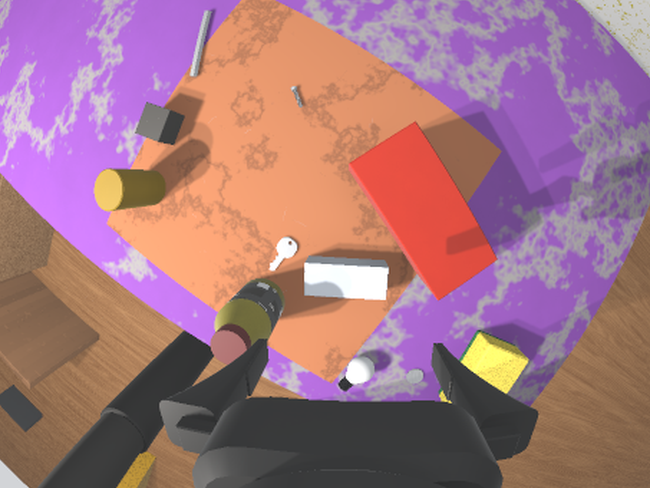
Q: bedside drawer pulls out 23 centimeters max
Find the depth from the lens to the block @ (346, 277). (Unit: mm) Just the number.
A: 303
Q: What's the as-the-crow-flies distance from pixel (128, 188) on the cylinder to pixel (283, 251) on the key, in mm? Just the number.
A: 165
